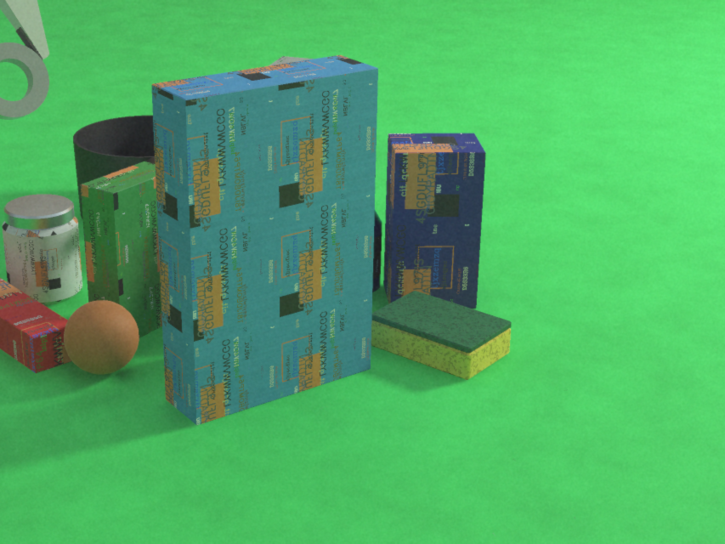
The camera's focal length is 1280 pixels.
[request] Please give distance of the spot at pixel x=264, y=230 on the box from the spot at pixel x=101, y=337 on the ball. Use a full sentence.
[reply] The Euclidean distance from the spot at pixel x=264, y=230 on the box to the spot at pixel x=101, y=337 on the ball measures 18.7 cm.
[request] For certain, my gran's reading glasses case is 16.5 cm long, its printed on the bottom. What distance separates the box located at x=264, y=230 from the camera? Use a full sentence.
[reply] The z-distance from the camera to the box located at x=264, y=230 is 105.1 cm.
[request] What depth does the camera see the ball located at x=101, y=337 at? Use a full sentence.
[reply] The ball located at x=101, y=337 has a depth from the camera of 111.9 cm.
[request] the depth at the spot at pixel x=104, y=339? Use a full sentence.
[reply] The camera sees the spot at pixel x=104, y=339 at a depth of 111.9 cm.
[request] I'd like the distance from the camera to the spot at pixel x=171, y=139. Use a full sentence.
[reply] The depth of the spot at pixel x=171, y=139 is 99.8 cm.
